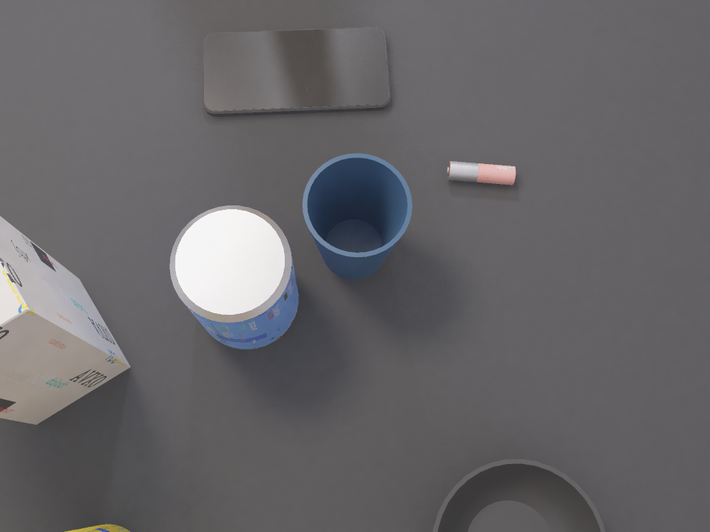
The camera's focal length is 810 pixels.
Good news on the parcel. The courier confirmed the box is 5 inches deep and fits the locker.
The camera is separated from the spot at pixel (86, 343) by 18.9 inches.
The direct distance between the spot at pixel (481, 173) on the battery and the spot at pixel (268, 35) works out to 7.9 inches.
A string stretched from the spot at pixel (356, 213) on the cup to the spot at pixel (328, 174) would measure 3 inches.
